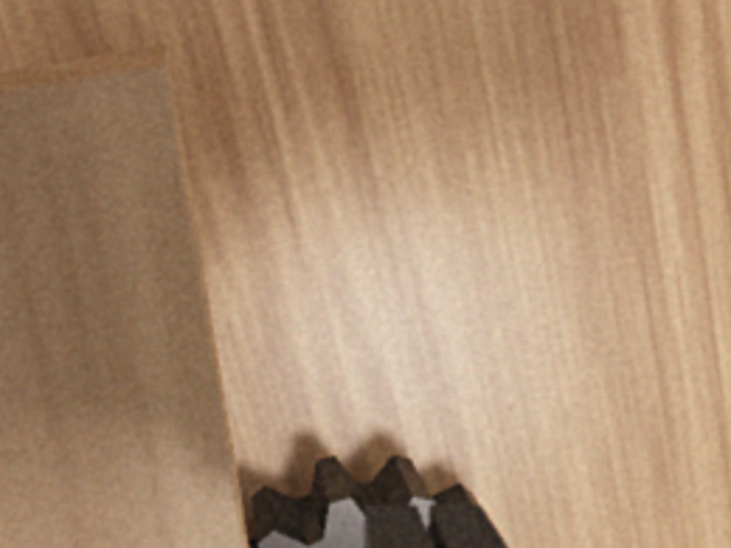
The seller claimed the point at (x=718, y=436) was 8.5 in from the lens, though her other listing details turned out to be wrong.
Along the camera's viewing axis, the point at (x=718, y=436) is 8 in out.
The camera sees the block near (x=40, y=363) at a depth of 5.1 in.
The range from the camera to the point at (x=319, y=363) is 7.5 in.
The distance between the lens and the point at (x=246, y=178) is 7.1 in.
